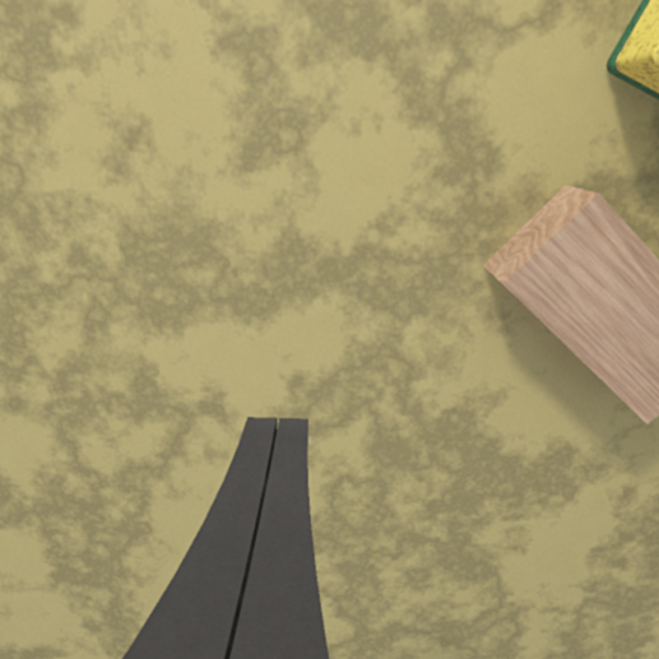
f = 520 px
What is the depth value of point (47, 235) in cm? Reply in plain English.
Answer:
Looks like 21.4 centimeters.
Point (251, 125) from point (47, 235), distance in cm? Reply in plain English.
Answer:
9.5 centimeters or so.
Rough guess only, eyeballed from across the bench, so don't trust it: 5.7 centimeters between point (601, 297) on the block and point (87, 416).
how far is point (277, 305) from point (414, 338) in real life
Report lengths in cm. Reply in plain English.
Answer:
That's roughly 6.2 centimeters.
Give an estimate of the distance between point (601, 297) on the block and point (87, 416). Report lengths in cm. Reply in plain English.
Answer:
Around 22.6 centimeters, point to point.
